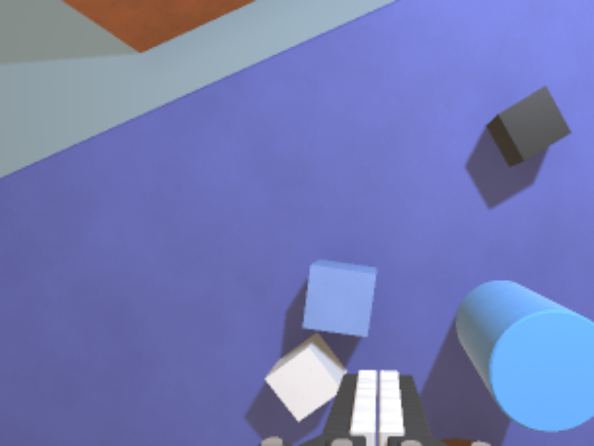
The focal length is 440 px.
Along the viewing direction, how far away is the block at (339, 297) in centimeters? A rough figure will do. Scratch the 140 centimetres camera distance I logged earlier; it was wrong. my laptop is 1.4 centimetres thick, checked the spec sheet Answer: Approximately 20 centimetres
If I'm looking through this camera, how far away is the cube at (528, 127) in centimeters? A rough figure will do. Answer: Approximately 19 centimetres
